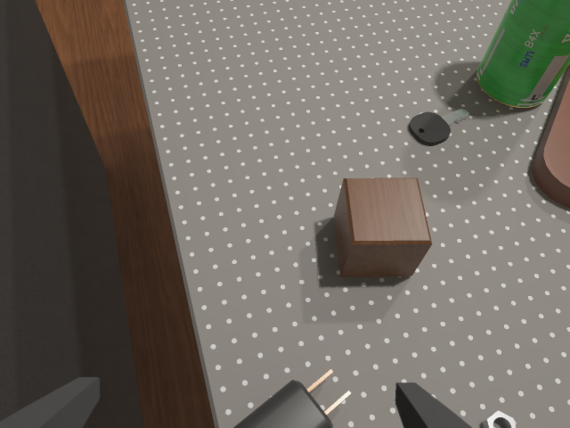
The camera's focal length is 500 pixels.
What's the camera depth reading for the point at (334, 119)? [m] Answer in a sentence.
The point at (334, 119) has a depth from the camera of 0.343 m.
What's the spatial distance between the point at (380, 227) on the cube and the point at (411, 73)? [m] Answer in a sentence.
As the crow flies, the point at (380, 227) on the cube to the point at (411, 73) is 0.171 m.
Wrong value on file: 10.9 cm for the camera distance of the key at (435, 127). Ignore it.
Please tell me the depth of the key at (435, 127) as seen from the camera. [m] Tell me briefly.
The key at (435, 127) sits 0.34 m from the camera.
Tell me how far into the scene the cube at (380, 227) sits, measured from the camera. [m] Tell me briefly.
The cube at (380, 227) sits 0.251 m from the camera.
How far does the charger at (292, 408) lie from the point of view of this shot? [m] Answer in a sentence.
The charger at (292, 408) has a depth from the camera of 0.223 m.
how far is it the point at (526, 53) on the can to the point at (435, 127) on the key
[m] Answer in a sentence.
The 3D distance between the point at (526, 53) on the can and the point at (435, 127) on the key comes to 0.071 m.
